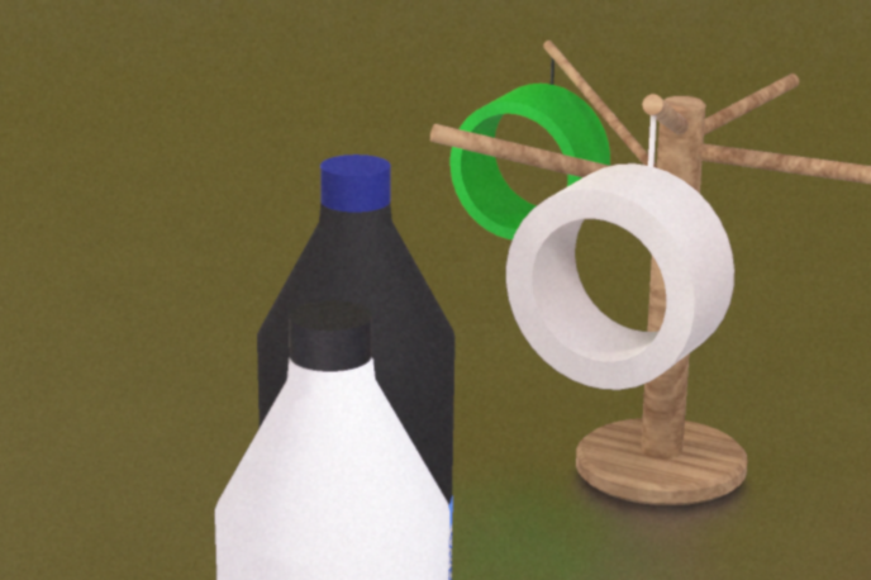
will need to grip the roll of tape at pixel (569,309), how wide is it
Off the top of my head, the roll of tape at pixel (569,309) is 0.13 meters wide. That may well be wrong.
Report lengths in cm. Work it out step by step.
Distance from the camera: about 118.7 cm
Endpoints: (529, 342), (709, 207)
Apparent size = sqrt((709 - 529)^2 + (342 - 207)^2) = 225 px
Focal length: about 2320 px
Actual size = distance from the camera * apparent size / focal length = 118.7 * 225 / 2320 = 11.5 cm
